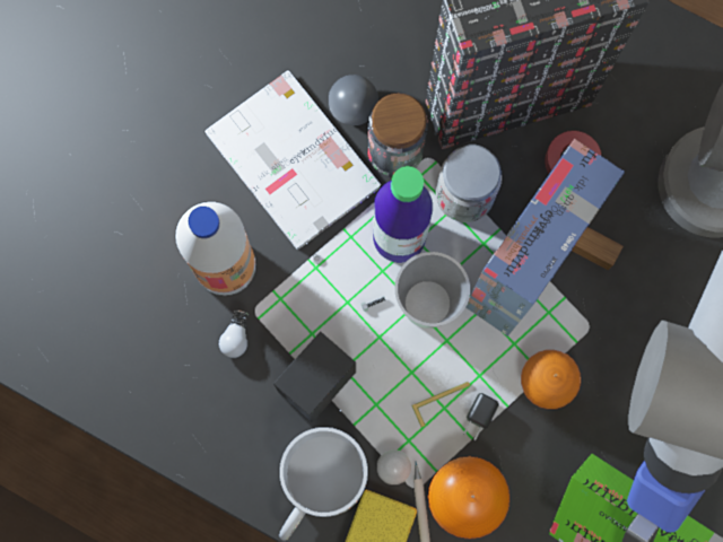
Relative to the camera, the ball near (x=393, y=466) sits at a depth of 133cm.
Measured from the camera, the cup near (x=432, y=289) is 140cm away.
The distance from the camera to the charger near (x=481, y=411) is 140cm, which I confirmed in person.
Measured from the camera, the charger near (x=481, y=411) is 140cm away.
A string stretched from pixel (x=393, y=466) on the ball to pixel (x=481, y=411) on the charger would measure 12cm.
